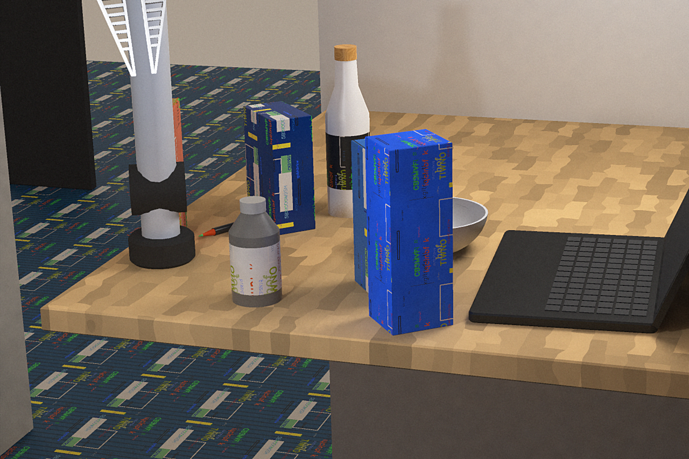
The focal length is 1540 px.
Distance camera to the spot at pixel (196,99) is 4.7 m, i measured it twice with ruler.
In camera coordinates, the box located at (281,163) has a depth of 1.53 m.
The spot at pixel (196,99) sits 4.7 m from the camera.
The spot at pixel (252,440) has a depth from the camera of 2.42 m.
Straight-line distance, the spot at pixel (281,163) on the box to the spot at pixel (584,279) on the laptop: 0.34 m.
